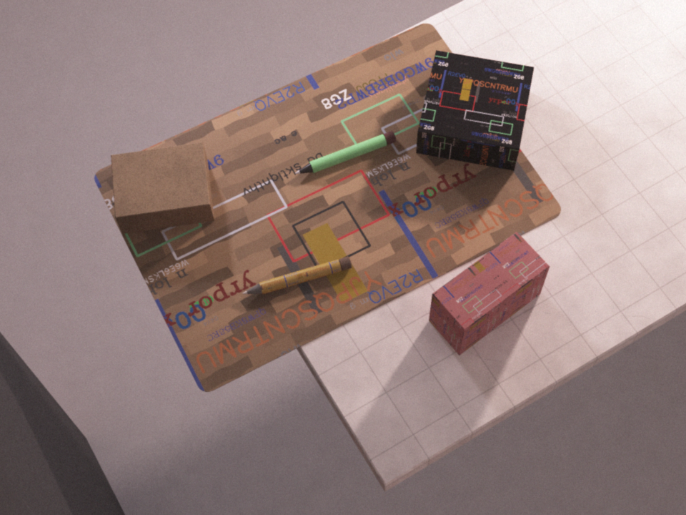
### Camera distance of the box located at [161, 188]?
approximately 1.32 m

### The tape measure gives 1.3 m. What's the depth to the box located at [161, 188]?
1.3 m

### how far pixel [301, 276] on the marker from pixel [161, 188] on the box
approximately 0.19 m

